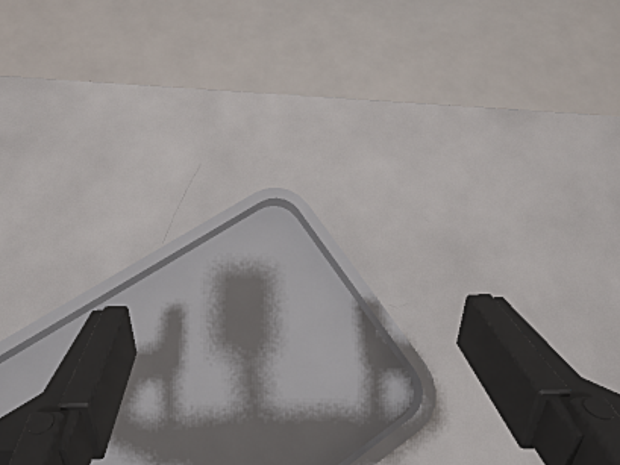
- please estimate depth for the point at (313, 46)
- 114.5 centimetres
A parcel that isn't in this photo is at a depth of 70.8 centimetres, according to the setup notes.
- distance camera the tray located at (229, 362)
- 23.8 centimetres
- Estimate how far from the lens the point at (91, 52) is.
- 104.9 centimetres
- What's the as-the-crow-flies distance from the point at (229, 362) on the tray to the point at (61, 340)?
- 9.3 centimetres
